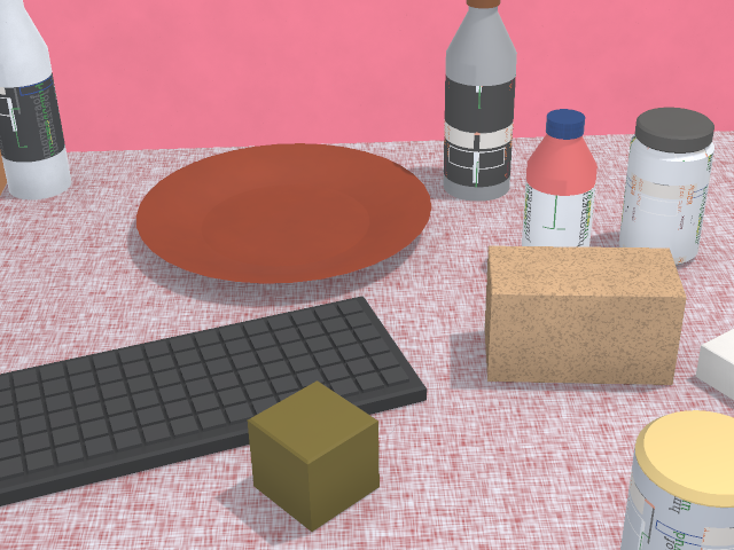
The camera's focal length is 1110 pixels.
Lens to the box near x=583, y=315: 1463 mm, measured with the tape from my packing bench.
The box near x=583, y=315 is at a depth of 1463 mm.
